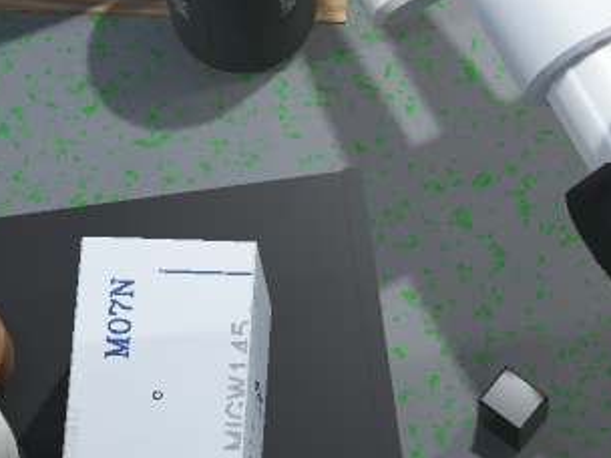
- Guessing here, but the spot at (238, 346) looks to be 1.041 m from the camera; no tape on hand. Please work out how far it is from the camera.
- Around 0.966 m.
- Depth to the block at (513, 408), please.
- I'd say 1.275 m.
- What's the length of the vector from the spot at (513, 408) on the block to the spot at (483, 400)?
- I'd say 0.015 m.
